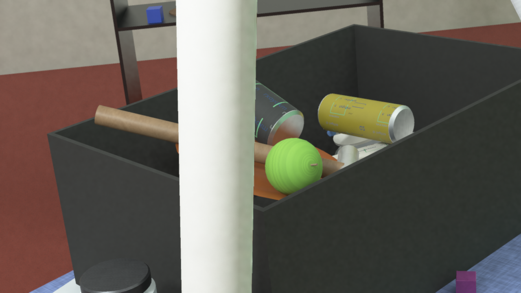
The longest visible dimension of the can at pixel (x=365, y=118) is 14 centimetres.
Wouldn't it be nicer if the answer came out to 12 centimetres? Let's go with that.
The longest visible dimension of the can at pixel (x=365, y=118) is 14 centimetres.
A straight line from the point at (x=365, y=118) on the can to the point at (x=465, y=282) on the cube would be 25 centimetres long.
